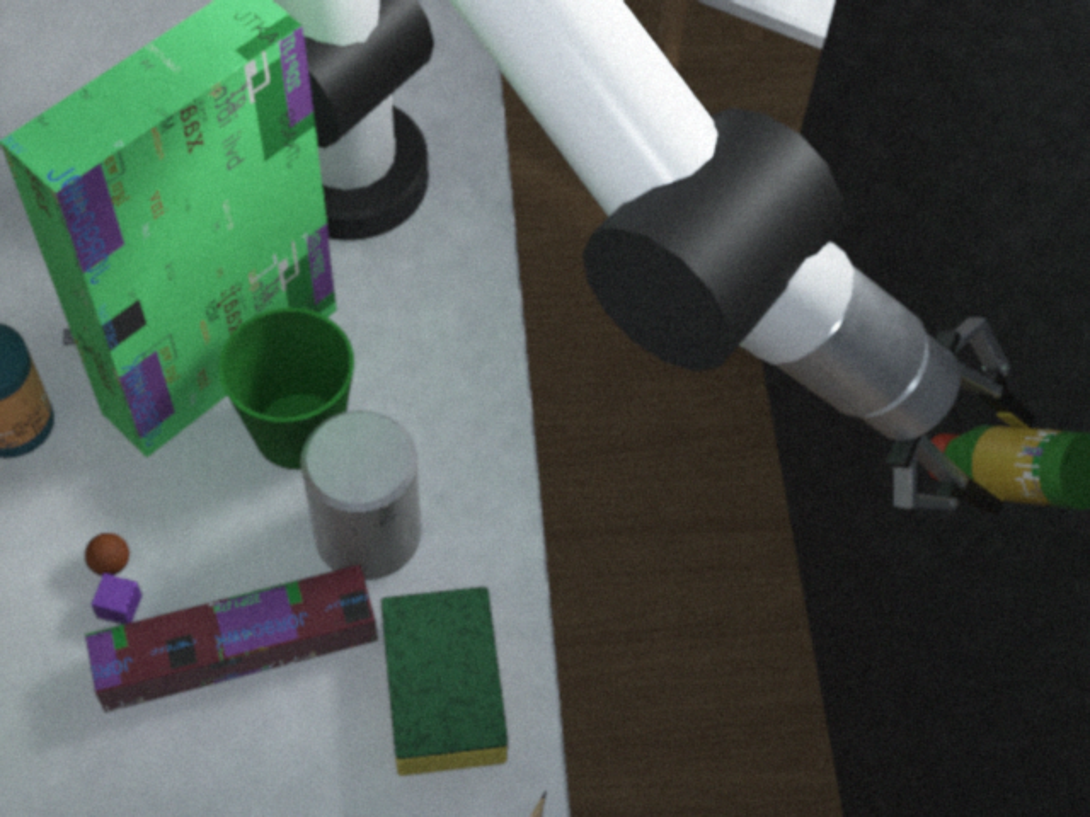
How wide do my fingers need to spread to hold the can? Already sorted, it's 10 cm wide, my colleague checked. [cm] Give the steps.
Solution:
Real size ≈ 10.0 cm (given)
So the width is 10.0 cm.
